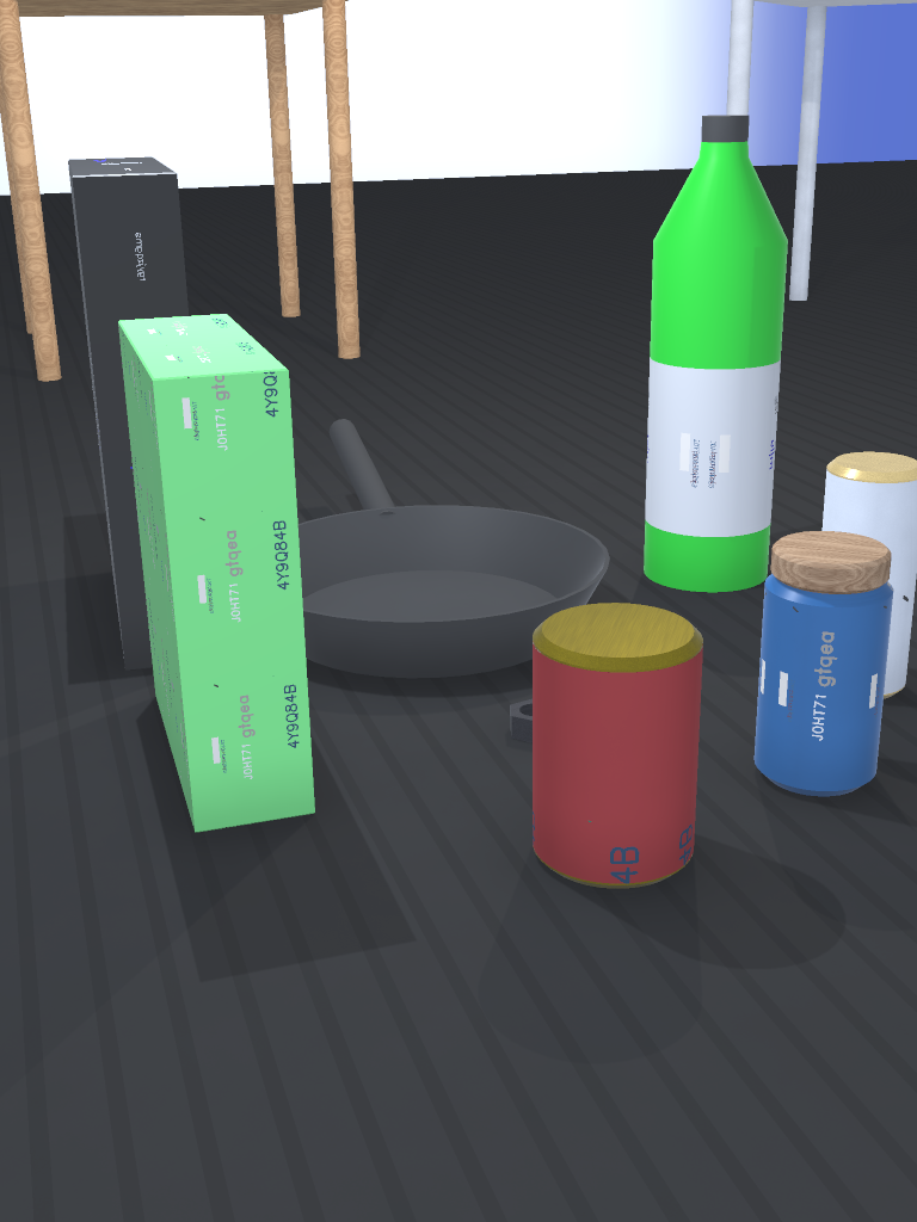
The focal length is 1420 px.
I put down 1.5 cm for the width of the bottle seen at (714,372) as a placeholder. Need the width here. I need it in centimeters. 8.5 centimeters
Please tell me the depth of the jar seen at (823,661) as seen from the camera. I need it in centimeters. 67.1 centimeters
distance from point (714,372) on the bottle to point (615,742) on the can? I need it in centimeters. 40.8 centimeters
